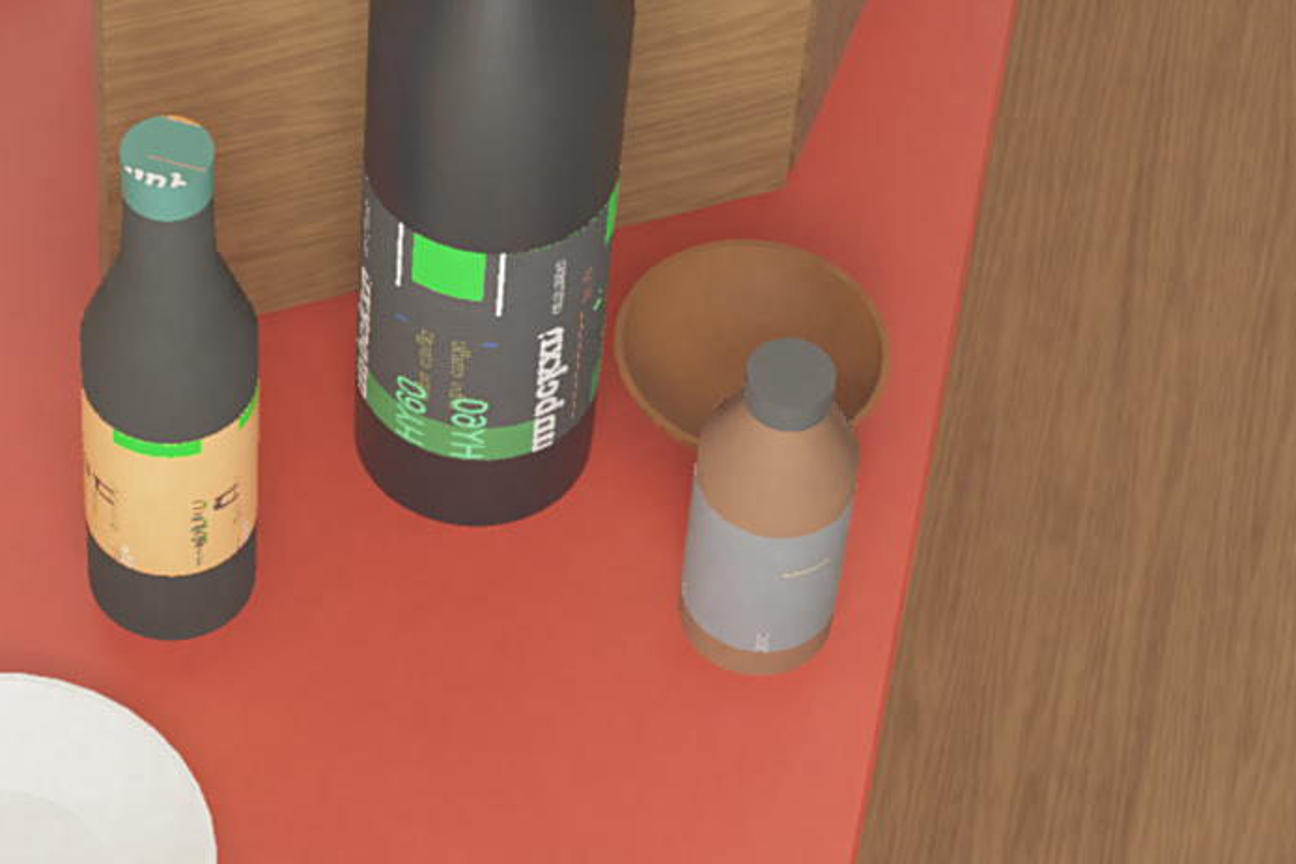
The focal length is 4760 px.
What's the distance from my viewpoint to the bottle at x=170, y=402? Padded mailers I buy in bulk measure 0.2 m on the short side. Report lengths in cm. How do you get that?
Actual size ≈ 5.9 cm
Opposite edges: (81, 378), (258, 378)
Apparent size = 258 − 81 = 177 px
Distance from the camera = focal length × actual size ÷ apparent size = 4760 × 5.9 ÷ 177 = 158.7 cm
